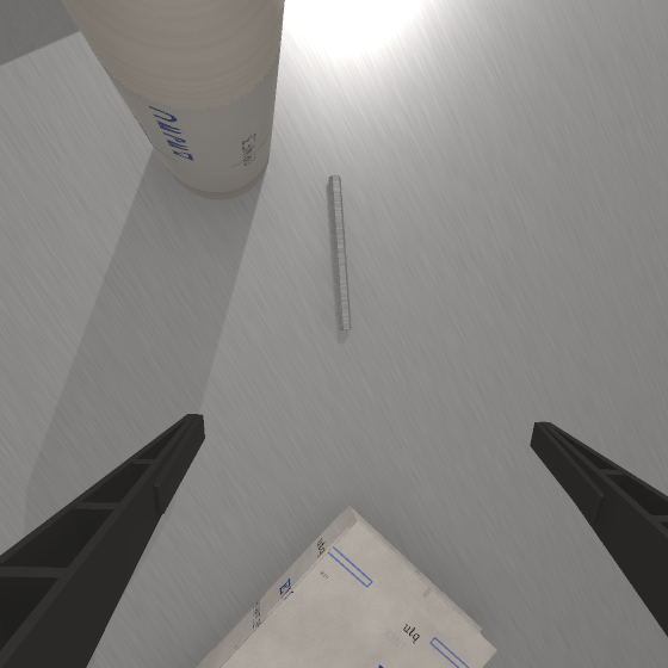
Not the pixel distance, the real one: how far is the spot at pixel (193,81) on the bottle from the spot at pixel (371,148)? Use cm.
14.2 cm
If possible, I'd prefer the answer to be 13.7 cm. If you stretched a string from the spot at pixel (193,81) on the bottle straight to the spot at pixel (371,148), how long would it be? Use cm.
14.2 cm
